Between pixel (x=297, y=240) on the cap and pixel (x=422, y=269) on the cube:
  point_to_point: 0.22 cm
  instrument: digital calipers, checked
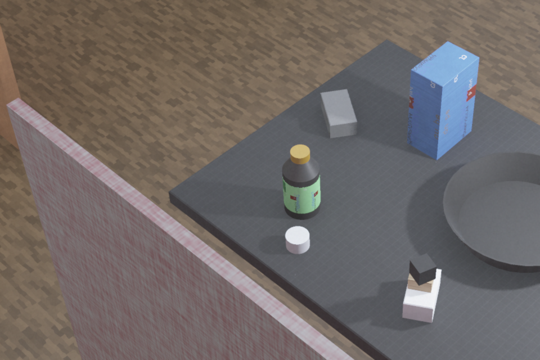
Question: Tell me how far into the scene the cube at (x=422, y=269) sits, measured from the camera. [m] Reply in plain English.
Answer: Close to 1.57 meters.

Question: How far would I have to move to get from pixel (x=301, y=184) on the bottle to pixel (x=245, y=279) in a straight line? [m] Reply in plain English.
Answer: Looks like 0.47 meters.

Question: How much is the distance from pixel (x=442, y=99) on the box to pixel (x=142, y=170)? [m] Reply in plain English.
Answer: I'd say 1.58 meters.

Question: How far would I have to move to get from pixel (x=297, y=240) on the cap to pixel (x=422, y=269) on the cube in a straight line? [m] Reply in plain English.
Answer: Roughly 0.22 meters. The 0.22 cm figure must have the wrong number or unit.

